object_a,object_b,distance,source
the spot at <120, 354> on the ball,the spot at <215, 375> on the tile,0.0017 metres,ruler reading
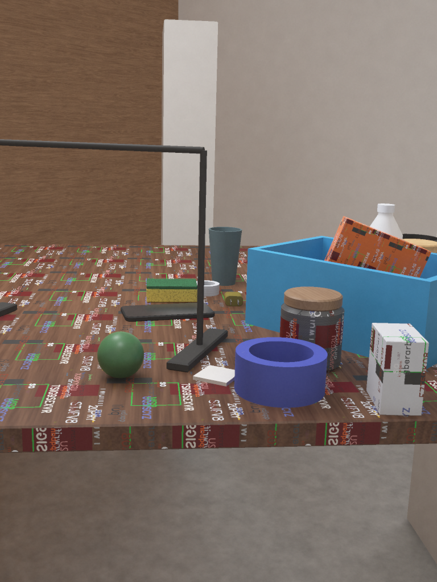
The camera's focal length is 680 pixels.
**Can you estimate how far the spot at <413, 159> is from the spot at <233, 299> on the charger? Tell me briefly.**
Looks like 2.779 metres.

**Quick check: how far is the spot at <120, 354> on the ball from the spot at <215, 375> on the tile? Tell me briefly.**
That 0.0017 metres doesn't fit this picture. I'd estimate 0.12 metres.

